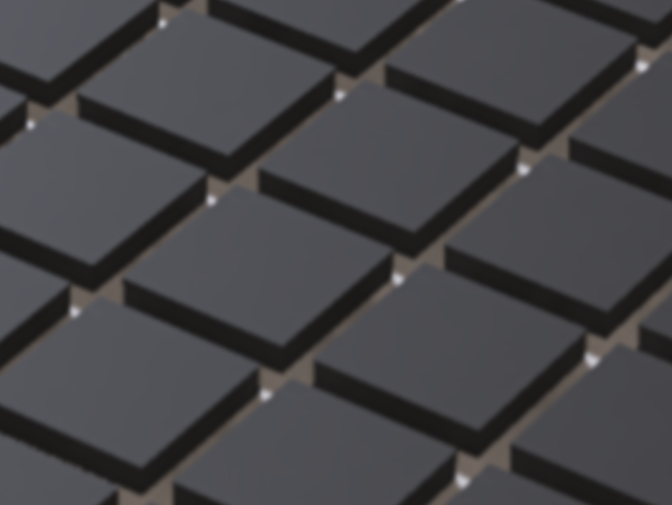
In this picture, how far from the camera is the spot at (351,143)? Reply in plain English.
The camera sees the spot at (351,143) at a depth of 44.7 cm.

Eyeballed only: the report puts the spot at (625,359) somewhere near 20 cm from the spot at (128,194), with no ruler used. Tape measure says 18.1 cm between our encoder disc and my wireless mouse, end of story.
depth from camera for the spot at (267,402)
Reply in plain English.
In camera coordinates, the spot at (267,402) has a depth of 41.9 cm.

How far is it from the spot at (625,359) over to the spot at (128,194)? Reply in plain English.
A string stretched from the spot at (625,359) to the spot at (128,194) would measure 4.6 cm.

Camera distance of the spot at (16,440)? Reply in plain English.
The z-distance from the camera to the spot at (16,440) is 41.9 cm.

